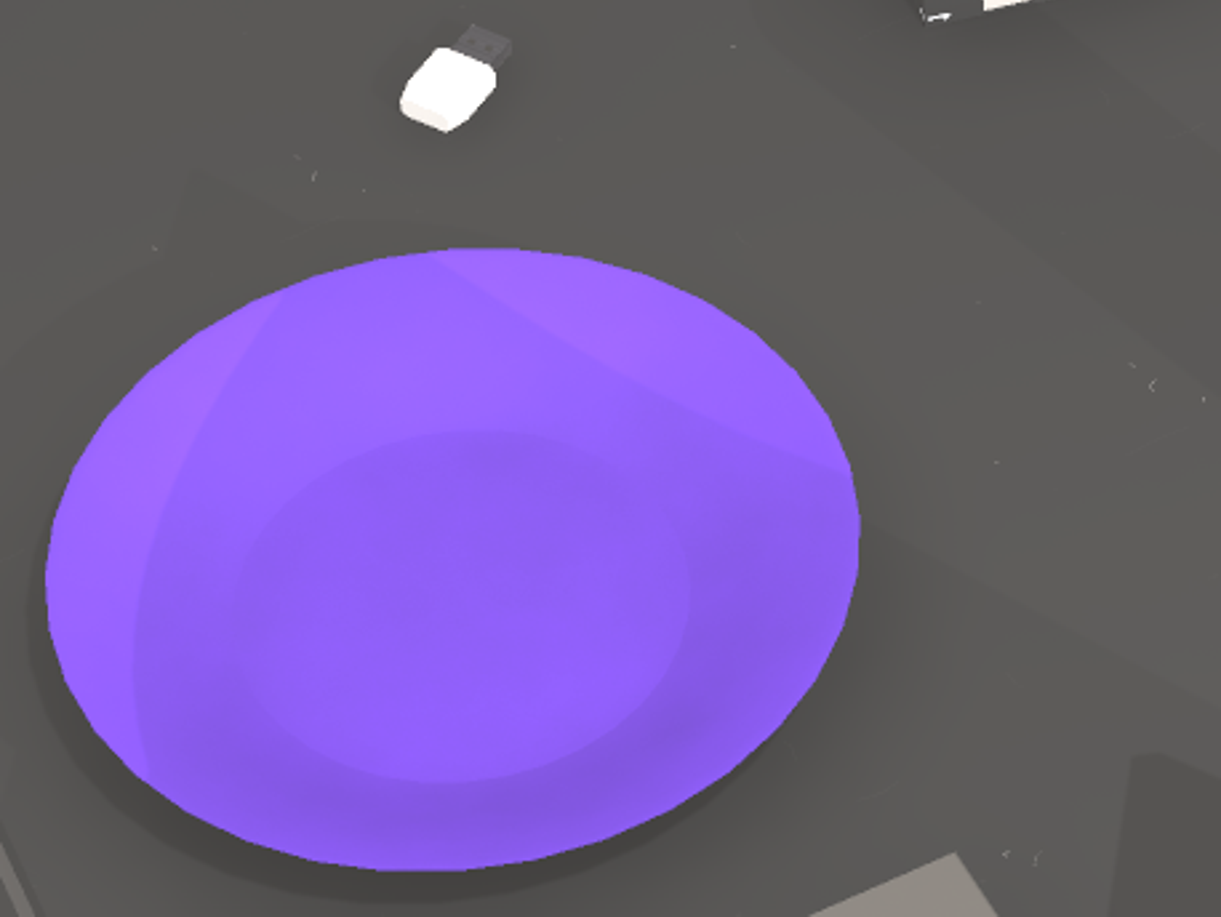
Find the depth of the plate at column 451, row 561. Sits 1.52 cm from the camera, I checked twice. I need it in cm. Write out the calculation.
1.52 cm can't be right, so I'll go by the picture.
True span ≈ 19.1 cm
Opposite edges: (49, 561), (857, 561)
Span in the image = 857 - 49 = 808 px
Focal length ≈ 6440 px
Depth = focal length · true span / span in the image = 6440 · 19.1 / 808 = 152.2 cm
